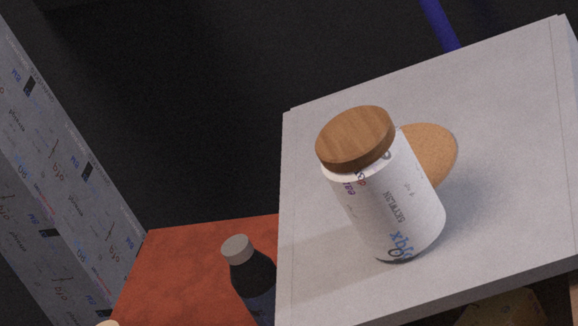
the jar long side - 0.13 meters.
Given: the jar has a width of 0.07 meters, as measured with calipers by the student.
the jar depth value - 1.71 meters.
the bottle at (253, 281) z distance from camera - 2.17 meters.
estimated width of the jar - 0.07 meters.
